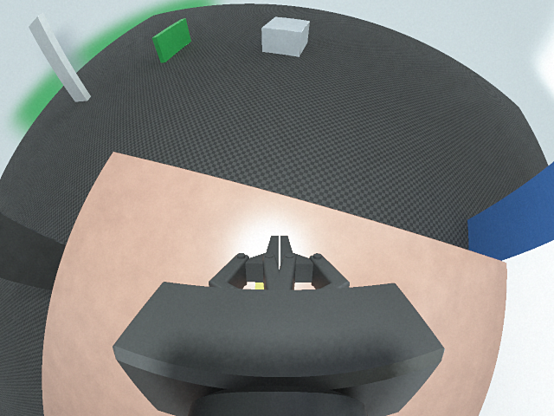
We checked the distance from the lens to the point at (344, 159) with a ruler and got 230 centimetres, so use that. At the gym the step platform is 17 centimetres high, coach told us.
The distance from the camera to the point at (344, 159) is 230 centimetres.
